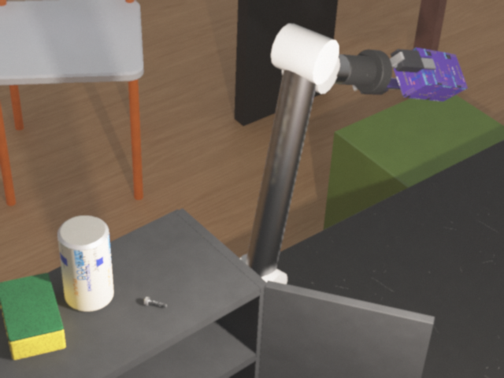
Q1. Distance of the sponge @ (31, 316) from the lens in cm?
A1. 126

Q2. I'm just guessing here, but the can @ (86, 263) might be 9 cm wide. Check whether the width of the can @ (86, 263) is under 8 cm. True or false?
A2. True

